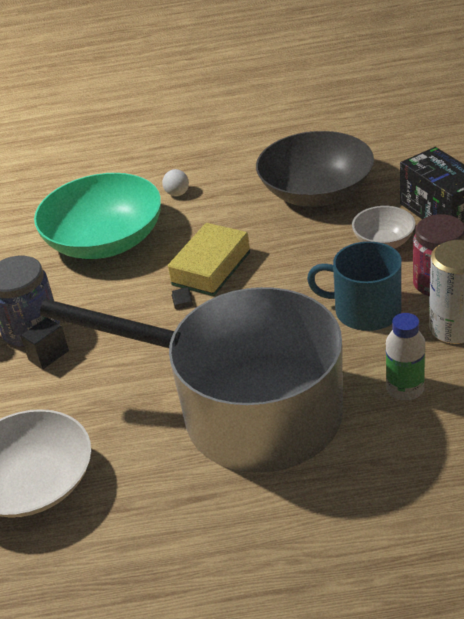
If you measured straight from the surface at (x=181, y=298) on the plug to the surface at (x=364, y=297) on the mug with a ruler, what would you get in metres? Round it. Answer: 0.27 meters
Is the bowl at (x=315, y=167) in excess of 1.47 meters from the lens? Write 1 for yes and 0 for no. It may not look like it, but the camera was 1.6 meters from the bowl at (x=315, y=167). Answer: 1
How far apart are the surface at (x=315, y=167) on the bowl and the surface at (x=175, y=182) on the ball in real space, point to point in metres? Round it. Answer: 0.23 meters
